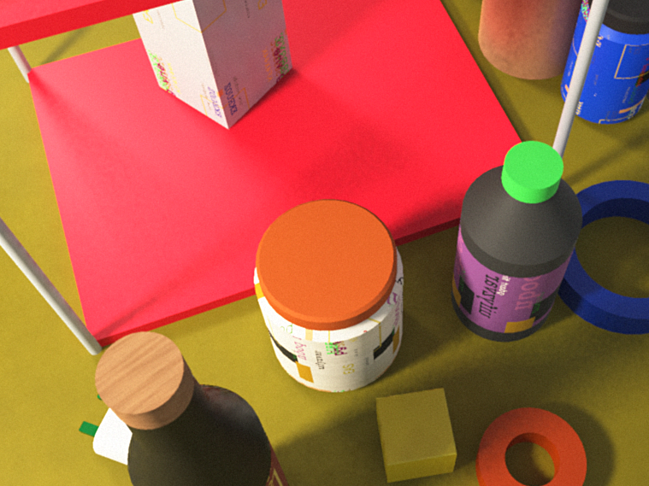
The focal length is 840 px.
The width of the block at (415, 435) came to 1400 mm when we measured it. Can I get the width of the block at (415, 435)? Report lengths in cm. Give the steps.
1400 mm can't be right, so I'll go by the picture.
Distance from the camera ≈ 47.2 cm
Edges: (380, 440), (451, 428)
Size in pixels = √((451 − 380)² + (440 − 428)²) = 72 px
True size = distance from the camera × size in pixels / focal length = 47.2 × 72 / 840 = 4.0 cm
